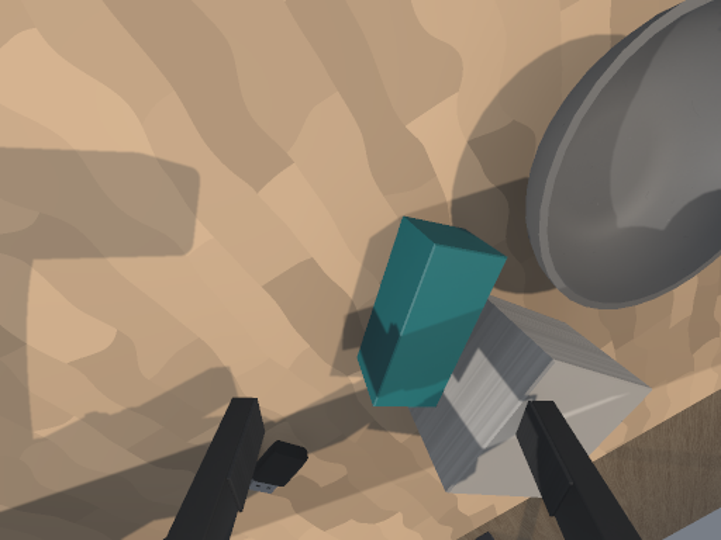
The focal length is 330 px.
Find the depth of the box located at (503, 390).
12.7 centimetres
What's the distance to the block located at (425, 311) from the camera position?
11.5 centimetres
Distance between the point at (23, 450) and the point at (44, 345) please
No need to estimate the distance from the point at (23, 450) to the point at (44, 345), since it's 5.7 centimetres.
5.7 centimetres
